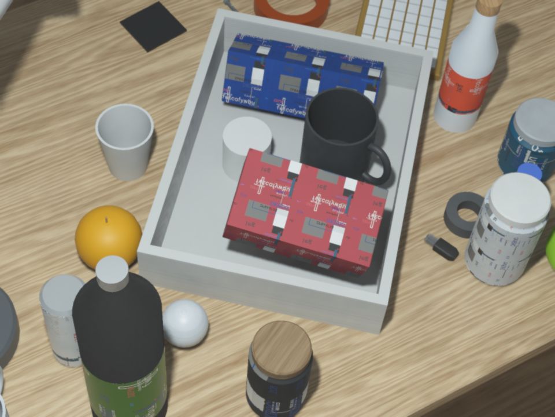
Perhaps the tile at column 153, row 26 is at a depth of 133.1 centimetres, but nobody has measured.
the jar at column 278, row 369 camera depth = 120 centimetres
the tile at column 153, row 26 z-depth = 161.7 centimetres
